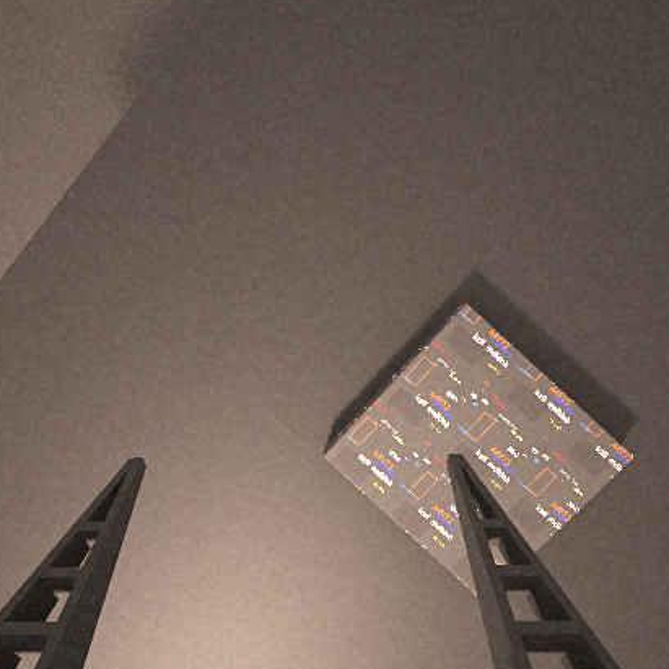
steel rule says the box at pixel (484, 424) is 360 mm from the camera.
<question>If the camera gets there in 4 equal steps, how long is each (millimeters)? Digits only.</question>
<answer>90</answer>
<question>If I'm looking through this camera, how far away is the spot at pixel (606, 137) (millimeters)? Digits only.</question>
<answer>385</answer>
